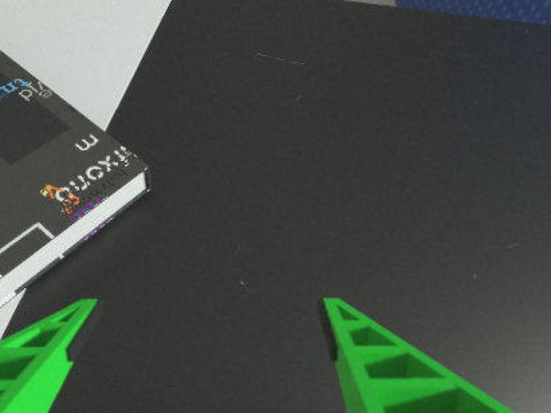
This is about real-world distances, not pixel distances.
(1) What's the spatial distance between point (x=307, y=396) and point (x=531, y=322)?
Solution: About 13.1 cm
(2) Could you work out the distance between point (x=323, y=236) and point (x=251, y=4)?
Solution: About 21.7 cm
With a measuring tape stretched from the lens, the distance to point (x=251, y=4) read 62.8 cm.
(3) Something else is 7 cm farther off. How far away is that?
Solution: 69.8 cm
